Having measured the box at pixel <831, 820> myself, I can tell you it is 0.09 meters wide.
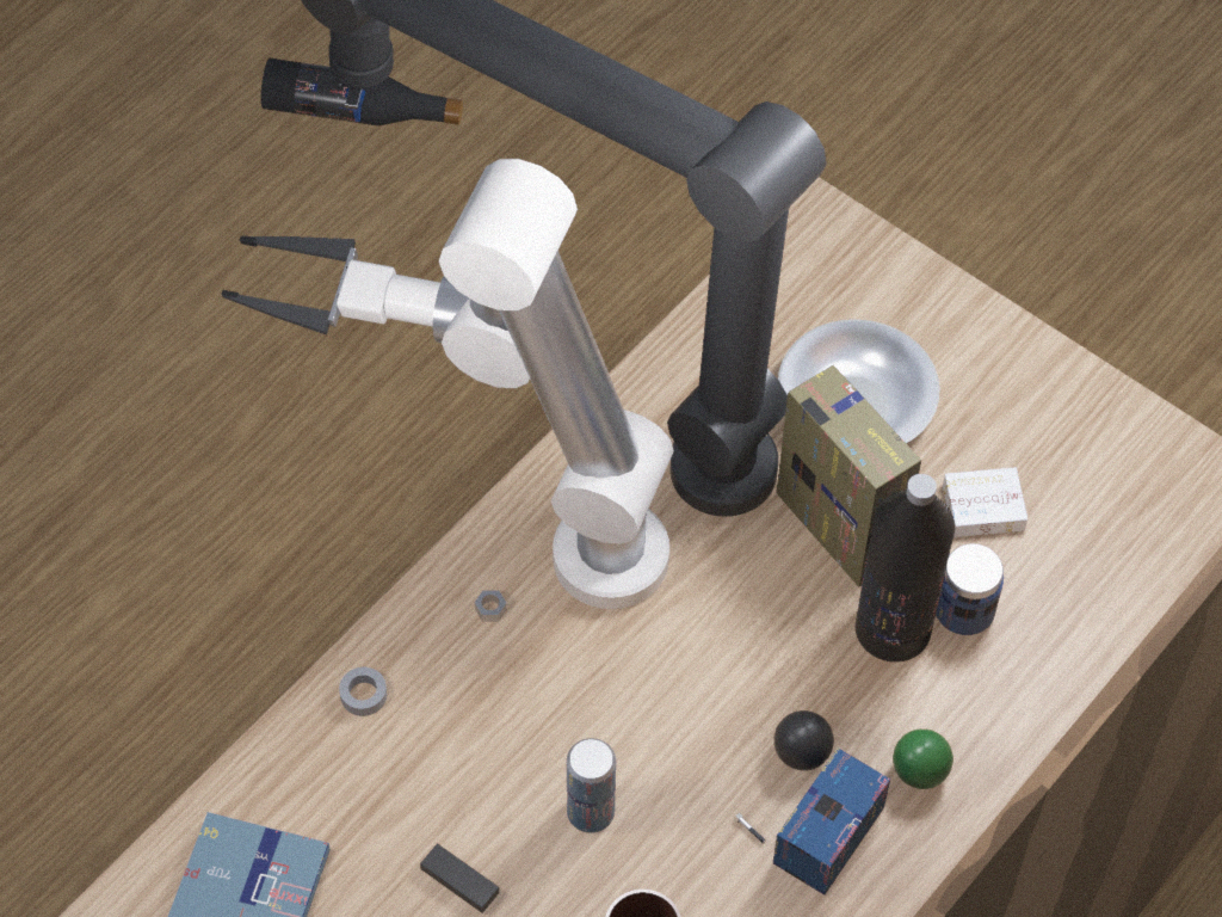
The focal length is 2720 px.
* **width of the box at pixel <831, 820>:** 0.09 meters
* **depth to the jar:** 3.58 meters
